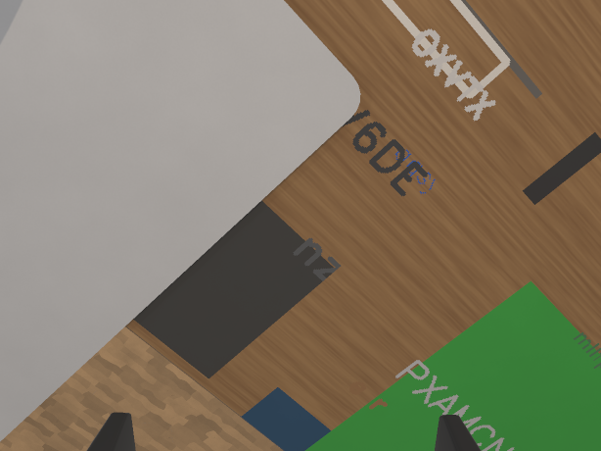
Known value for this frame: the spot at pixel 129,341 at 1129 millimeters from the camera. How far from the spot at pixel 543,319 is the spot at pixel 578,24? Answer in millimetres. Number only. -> 122
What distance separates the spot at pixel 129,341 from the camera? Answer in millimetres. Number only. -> 1129
